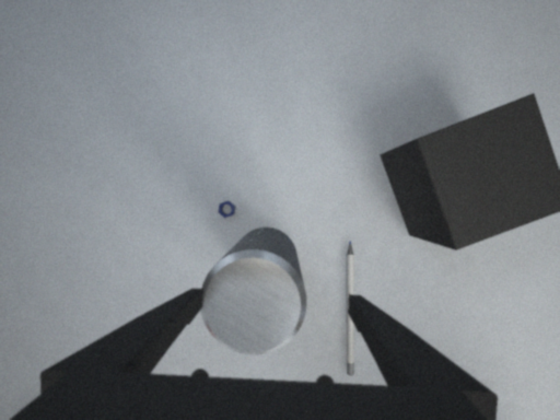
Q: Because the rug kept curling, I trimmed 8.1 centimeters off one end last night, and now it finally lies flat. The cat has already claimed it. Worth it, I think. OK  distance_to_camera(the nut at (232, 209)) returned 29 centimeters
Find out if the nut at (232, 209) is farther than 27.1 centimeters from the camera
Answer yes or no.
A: yes
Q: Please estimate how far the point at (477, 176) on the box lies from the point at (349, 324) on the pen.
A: 19.9 centimeters
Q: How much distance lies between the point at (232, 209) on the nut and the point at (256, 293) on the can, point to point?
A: 14 centimeters
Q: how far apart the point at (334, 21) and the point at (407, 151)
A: 17.6 centimeters
